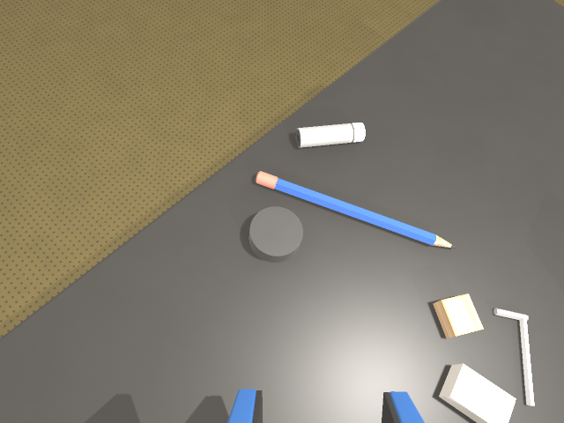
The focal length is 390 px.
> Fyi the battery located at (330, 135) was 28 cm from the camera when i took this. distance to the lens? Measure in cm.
28
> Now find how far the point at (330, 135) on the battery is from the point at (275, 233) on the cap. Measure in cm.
8.8
